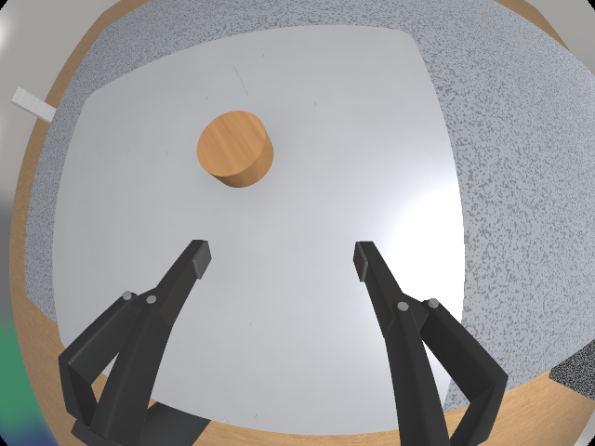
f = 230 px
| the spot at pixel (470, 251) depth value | 13.2 centimetres |
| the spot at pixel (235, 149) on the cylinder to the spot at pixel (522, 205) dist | 23.6 centimetres |
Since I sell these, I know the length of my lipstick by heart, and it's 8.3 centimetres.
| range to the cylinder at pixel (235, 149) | 12.9 centimetres |
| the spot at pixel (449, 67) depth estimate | 15.2 centimetres |
